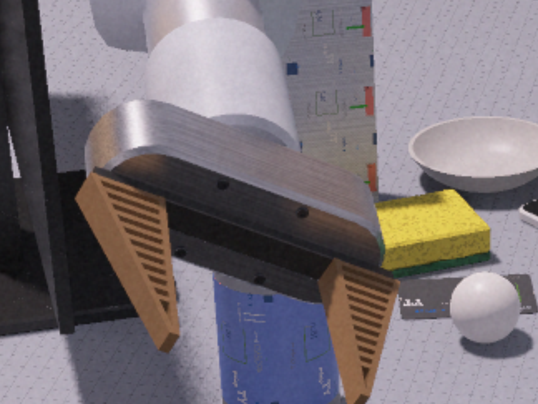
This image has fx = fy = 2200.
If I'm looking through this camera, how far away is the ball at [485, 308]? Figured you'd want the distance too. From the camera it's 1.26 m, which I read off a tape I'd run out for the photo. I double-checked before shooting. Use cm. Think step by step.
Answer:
Depth: about 126.0 cm (given)
There's nothing to calculate: the depth is 126.0 cm.
